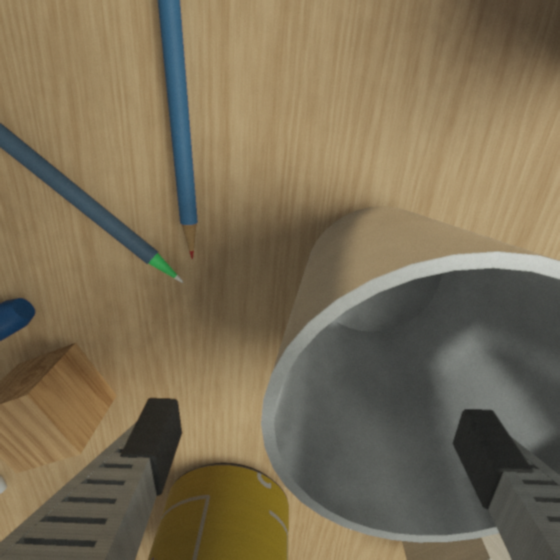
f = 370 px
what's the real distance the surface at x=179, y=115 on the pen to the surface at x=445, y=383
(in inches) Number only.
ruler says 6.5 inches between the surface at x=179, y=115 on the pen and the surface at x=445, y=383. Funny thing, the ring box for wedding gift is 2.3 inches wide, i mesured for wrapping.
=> 6.5
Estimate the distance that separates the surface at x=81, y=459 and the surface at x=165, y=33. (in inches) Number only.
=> 10.8
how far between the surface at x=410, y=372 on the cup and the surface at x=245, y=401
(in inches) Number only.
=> 4.3
